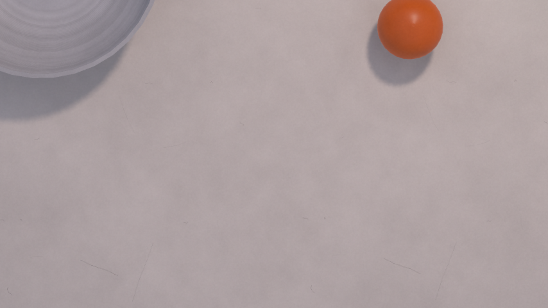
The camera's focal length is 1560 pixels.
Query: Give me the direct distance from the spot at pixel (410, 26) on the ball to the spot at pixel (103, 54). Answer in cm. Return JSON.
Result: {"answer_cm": 21.5}
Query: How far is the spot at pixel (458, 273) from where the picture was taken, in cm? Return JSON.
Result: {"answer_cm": 113.9}
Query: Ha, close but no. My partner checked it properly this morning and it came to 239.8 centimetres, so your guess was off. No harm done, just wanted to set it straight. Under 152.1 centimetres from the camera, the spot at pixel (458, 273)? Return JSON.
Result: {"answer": false}
